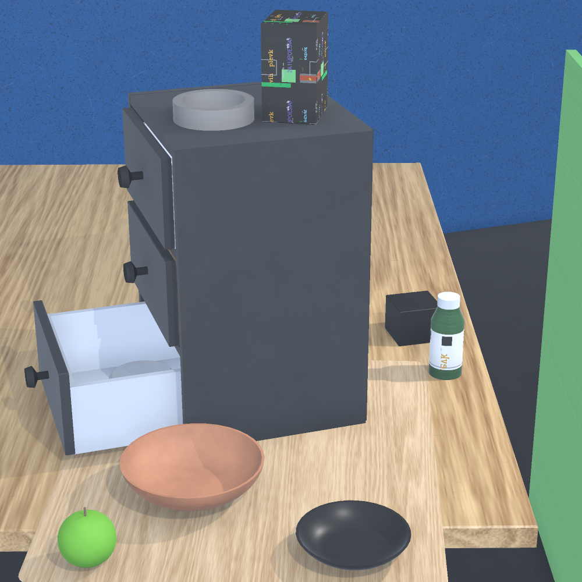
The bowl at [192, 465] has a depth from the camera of 1.6 m.
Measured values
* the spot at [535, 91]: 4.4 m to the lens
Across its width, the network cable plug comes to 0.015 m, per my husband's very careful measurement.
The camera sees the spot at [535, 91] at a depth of 4.4 m.
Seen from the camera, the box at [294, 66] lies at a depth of 1.5 m.
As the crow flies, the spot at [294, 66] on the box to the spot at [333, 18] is 2.6 m.
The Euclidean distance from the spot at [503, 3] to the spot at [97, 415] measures 3 m.
